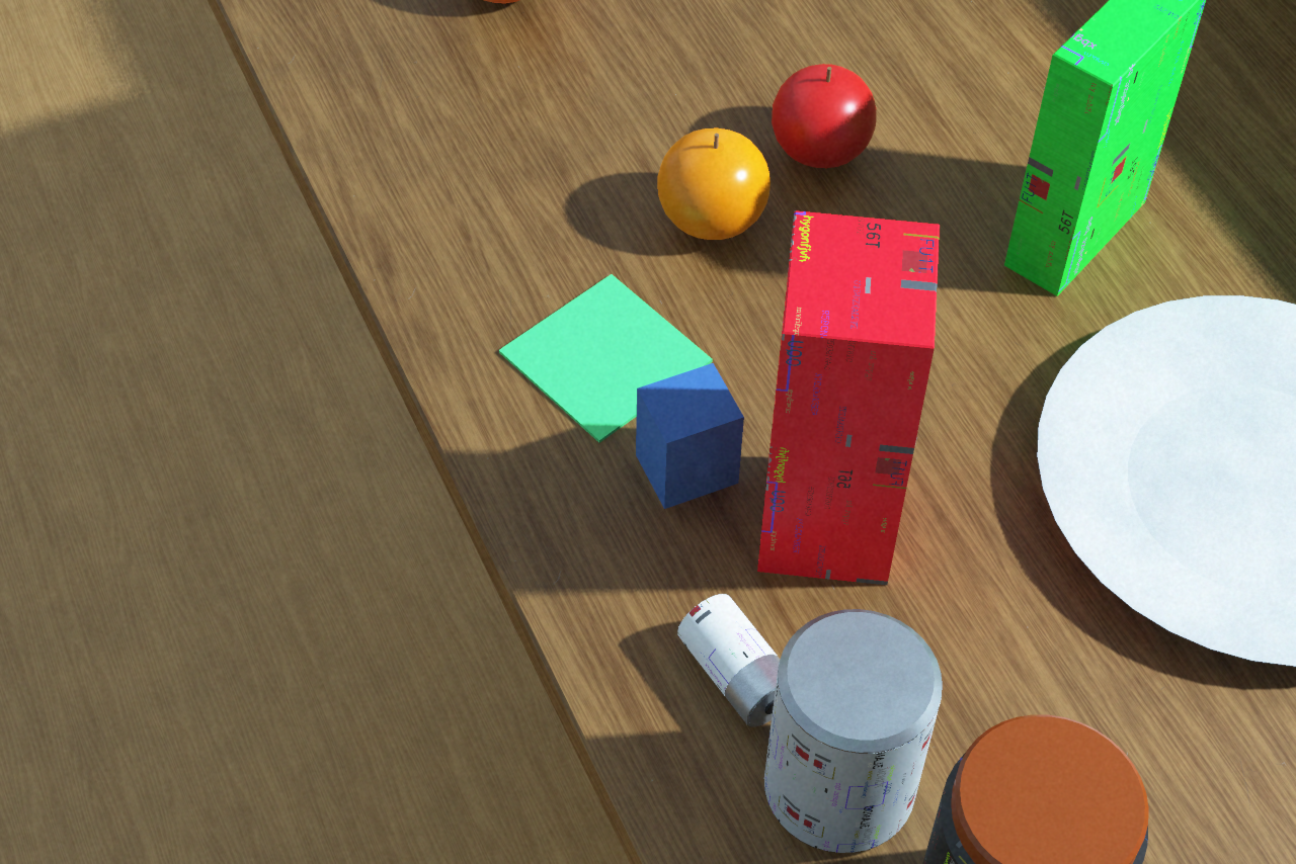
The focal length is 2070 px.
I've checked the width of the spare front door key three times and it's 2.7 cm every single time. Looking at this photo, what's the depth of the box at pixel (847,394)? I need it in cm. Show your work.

Actual size ≈ 6.8 cm
Edge pixels: (775, 390), (921, 405)
Size in pixels = √((921 - 775)² + (405 - 390)²) = 147 px
Distance from the camera = focal length · actual size / size in pixels = 2070 · 6.8 / 147 = 95.8 cm
